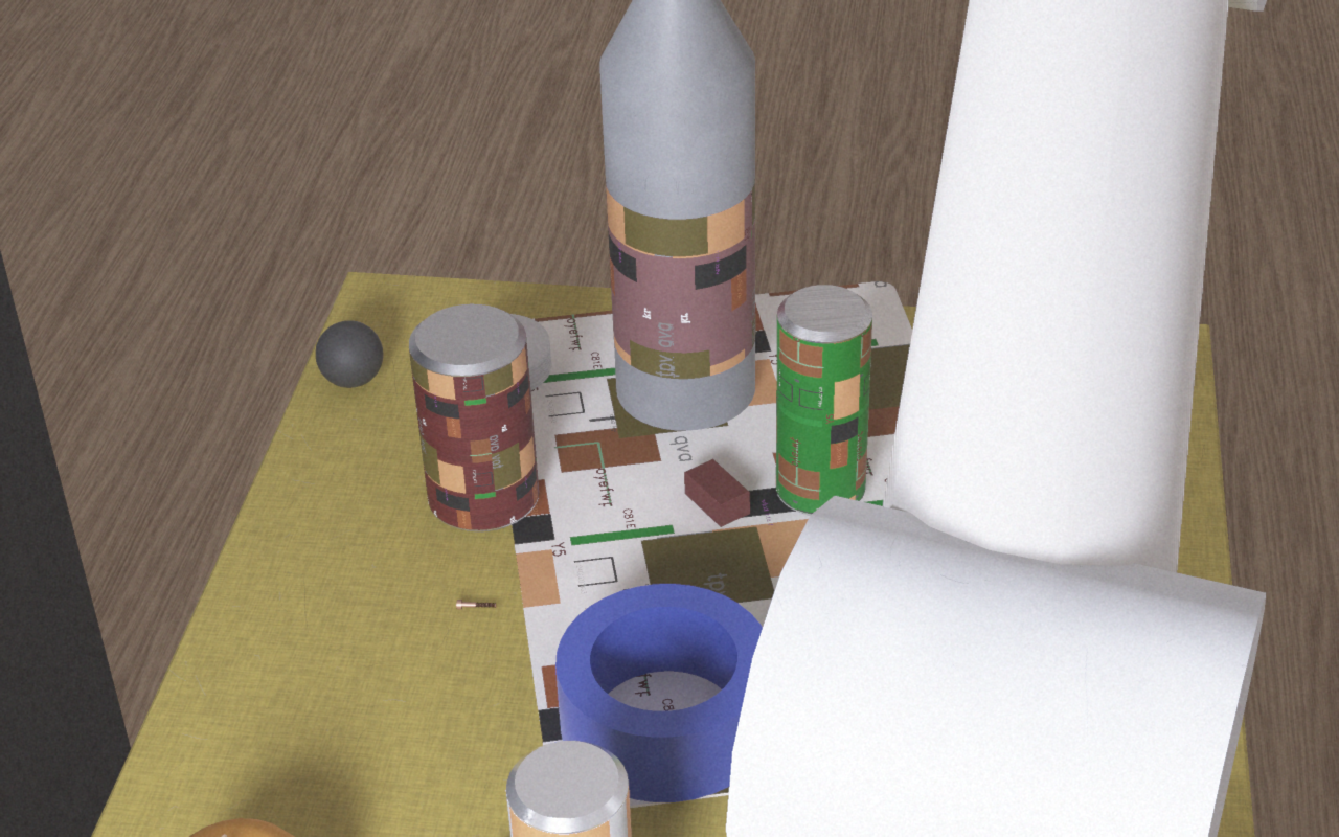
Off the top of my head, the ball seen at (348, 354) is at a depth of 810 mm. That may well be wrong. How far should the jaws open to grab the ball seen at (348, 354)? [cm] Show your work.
Distance from the camera ≈ 135.4 cm
Edges: (319, 339), (379, 369)
Size in the image = √((379 - 319)² + (369 - 339)²) = 67 px
Focal length ≈ 2160 px
True size = distance from the camera · size in the image / focal length = 135.4 · 67 / 2160 = 4.2 cm
